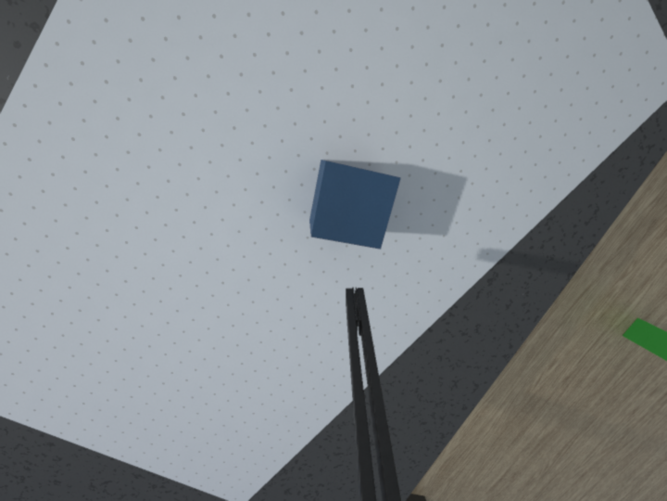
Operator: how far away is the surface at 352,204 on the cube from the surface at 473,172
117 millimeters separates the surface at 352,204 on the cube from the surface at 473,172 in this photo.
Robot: 117 millimeters
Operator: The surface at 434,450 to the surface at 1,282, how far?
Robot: 447 millimeters
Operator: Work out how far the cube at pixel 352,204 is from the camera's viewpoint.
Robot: 168 millimeters
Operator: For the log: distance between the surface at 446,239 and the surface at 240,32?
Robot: 211 millimeters
